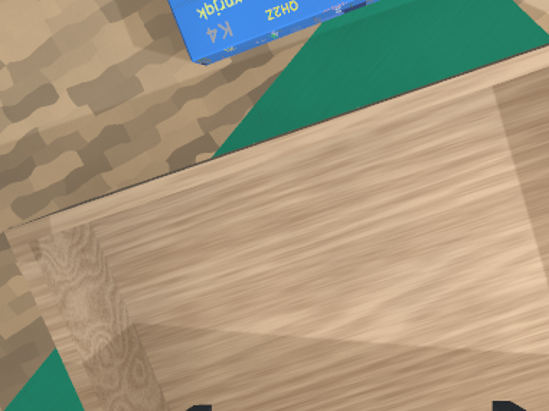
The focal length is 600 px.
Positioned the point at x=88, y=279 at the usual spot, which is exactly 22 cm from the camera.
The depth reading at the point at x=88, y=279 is 22 cm.
